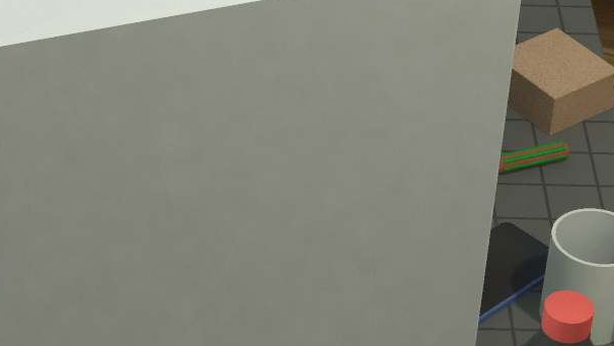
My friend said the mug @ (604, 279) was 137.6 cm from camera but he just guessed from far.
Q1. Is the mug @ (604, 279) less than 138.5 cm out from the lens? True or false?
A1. false

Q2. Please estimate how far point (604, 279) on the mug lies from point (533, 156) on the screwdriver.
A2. 23.8 cm

